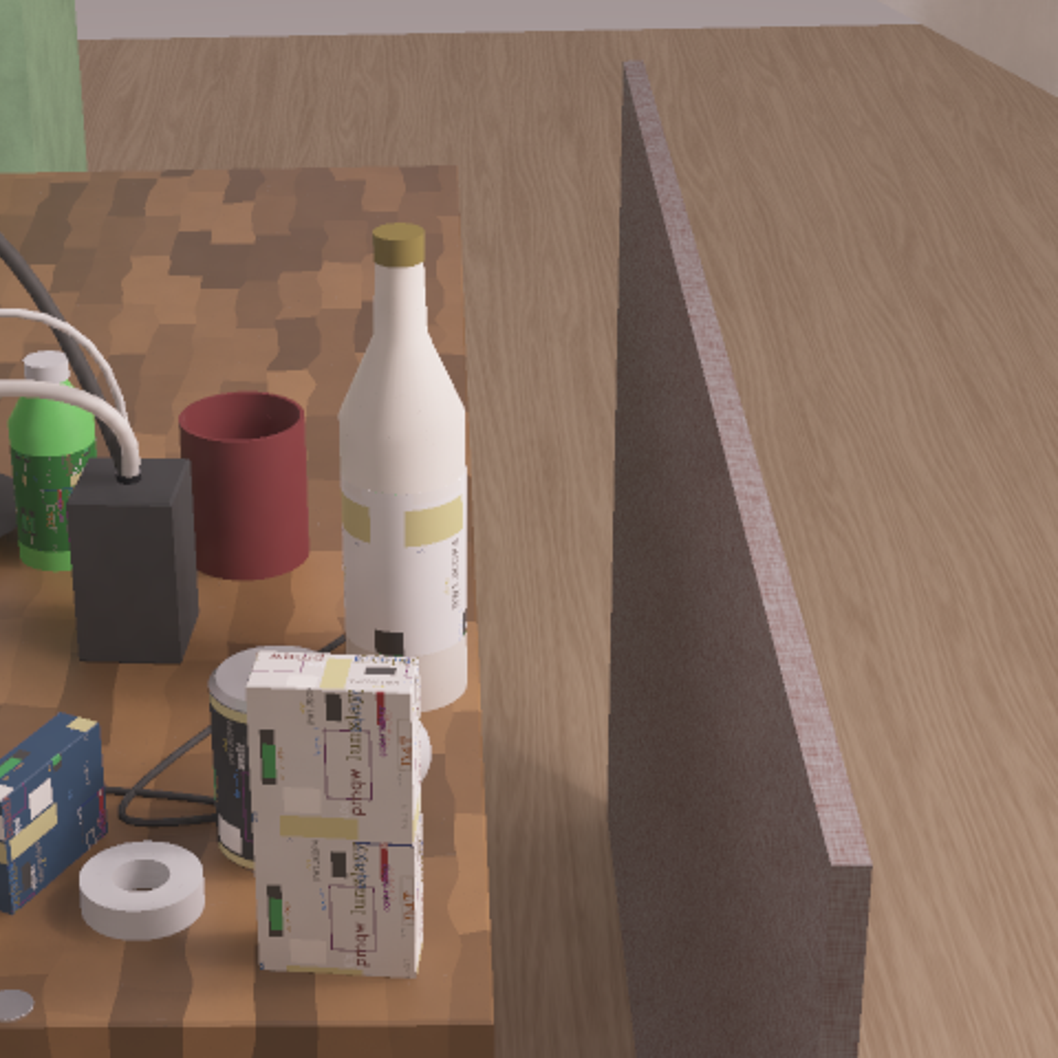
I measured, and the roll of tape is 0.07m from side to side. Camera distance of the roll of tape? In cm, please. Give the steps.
Physical span ~ 7.0 cm (given)
Edges: (80, 891), (203, 891)
Span in pixels = 203 - 80 = 123 px
Focal length ~ 2550 px
Distance = focal length * physical span / span in pixels = 2550 * 7.0 / 123 = 145.1 cm
